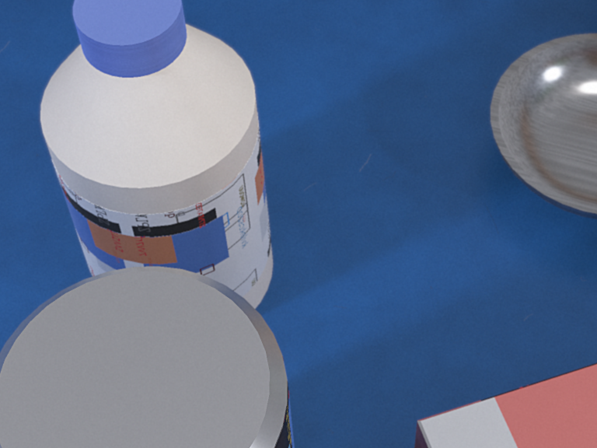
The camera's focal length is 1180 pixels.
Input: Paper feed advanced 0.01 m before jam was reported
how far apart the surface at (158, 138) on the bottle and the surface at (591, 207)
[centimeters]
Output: 16.5 cm.
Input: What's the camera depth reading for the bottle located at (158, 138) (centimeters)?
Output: 33.7 cm.
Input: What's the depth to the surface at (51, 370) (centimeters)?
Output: 28.8 cm.
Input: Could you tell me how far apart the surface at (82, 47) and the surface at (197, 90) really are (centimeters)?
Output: 3.4 cm.
